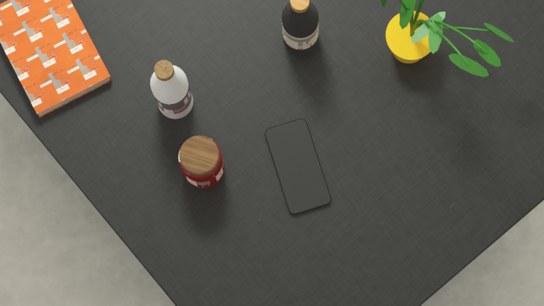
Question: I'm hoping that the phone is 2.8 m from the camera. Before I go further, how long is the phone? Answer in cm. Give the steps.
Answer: Depth ≈ 279.2 cm
Edges: (284, 123), (311, 209)
Size in pixels = √((311 − 284)² + (209 − 123)²) = 90 px
Focal length ≈ 1670 px
Actual size = depth × size in pixels / focal length = 279.2 × 90 / 1670 = 15.0 cm
